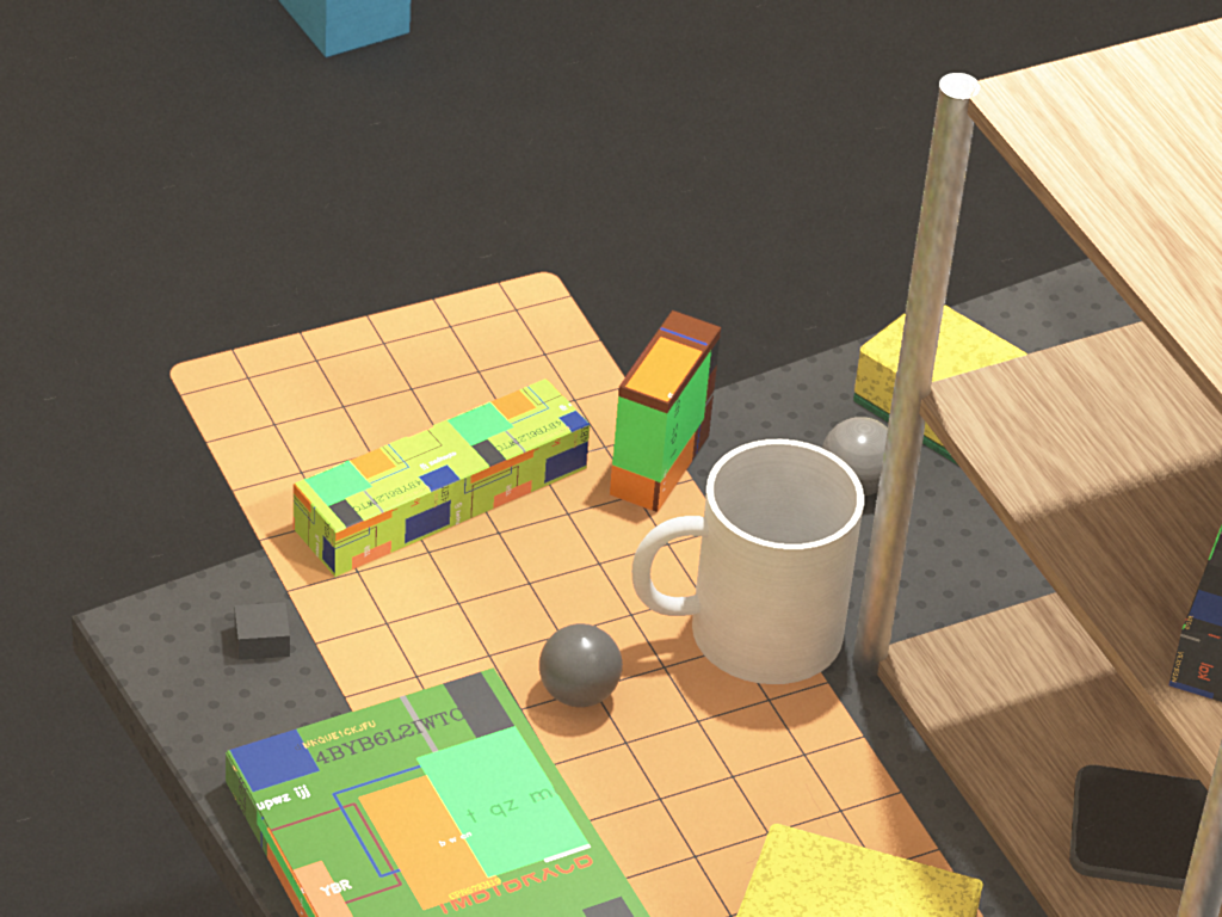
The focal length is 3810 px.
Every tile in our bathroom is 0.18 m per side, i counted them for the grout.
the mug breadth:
0.12 m
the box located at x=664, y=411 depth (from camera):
2.01 m
